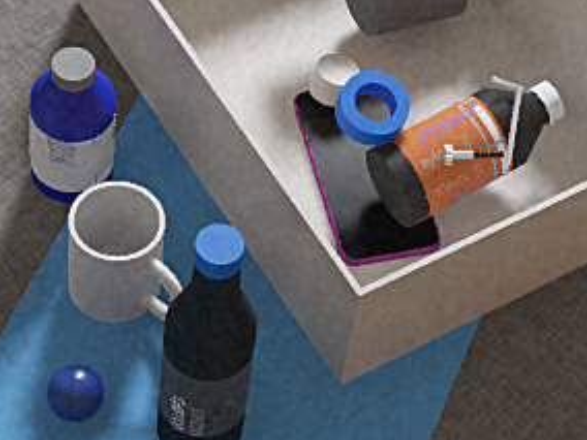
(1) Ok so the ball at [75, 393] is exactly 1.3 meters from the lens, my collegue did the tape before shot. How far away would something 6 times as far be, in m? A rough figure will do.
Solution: 7.8 meters
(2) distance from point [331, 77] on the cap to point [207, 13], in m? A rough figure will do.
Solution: 0.1 meters
